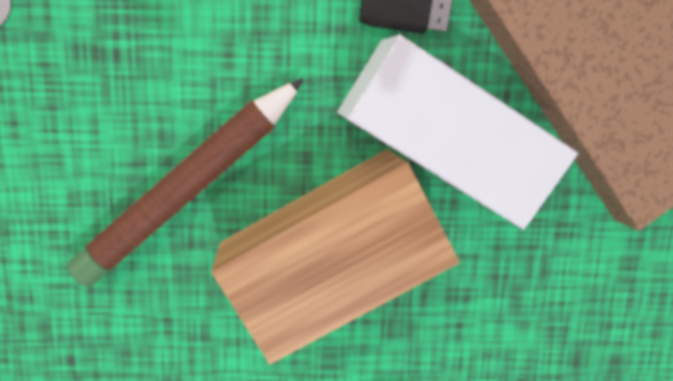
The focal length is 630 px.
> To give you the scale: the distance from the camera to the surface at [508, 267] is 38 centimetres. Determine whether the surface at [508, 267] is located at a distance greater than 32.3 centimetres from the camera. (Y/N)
Y
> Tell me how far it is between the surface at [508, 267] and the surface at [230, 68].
19.8 centimetres
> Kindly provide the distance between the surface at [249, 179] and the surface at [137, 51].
9.1 centimetres
